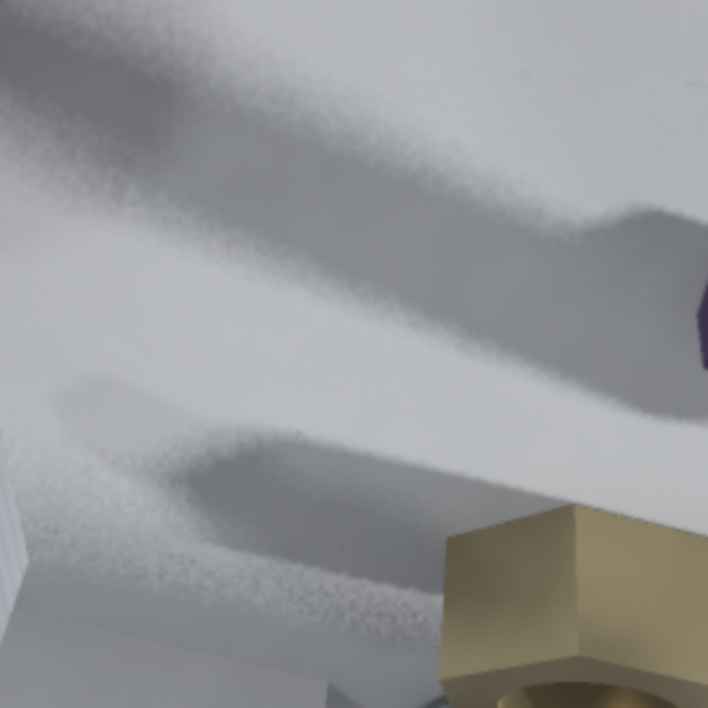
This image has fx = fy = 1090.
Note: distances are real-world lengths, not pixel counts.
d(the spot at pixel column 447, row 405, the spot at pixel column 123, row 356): 4 cm.
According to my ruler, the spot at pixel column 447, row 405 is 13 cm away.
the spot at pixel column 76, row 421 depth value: 14 cm.
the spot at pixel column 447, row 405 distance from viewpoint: 13 cm.
